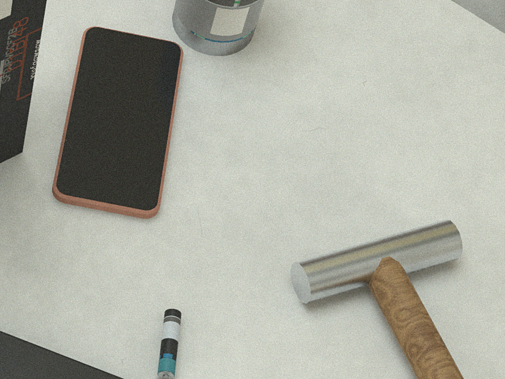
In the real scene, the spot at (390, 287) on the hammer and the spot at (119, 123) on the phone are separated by 20.8 cm, point to point.
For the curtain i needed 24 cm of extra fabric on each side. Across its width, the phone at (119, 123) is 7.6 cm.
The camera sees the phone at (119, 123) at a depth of 126.3 cm.
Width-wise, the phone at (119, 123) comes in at 7.6 cm.
